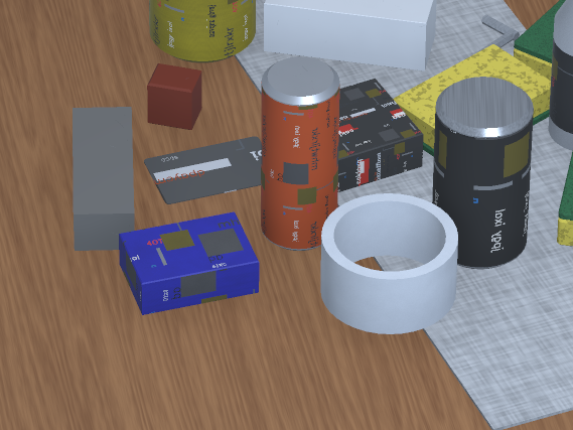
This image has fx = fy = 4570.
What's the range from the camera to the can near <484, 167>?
The depth of the can near <484, 167> is 3.09 meters.
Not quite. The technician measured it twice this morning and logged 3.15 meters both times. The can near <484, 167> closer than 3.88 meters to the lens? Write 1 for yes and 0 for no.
1
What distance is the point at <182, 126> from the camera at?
Seen from the camera, the point at <182, 126> lies at a depth of 3.34 meters.
